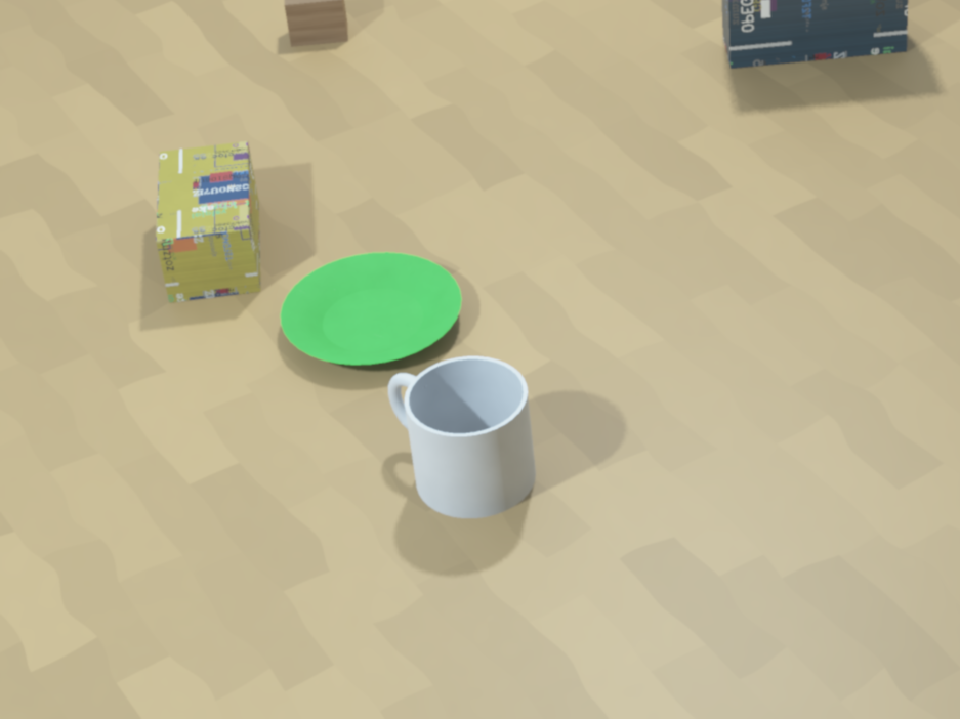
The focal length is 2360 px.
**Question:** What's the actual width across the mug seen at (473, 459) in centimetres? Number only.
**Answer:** 9

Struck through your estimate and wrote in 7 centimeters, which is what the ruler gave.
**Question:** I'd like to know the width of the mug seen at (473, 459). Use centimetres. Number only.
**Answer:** 7

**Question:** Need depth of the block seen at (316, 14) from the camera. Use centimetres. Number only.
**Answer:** 176

